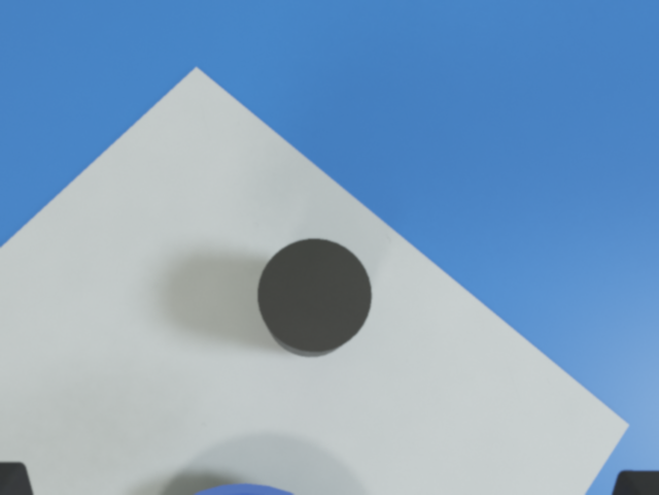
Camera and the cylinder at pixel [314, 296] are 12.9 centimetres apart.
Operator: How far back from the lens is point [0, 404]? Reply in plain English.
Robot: The depth at point [0, 404] is 14.7 centimetres.
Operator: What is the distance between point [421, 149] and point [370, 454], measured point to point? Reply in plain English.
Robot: The vector from point [421, 149] to point [370, 454] has a length of 9.7 centimetres.
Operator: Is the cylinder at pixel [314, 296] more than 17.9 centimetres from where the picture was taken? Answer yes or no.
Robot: No
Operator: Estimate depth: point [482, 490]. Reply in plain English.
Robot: The range from the camera to point [482, 490] is 15 centimetres.
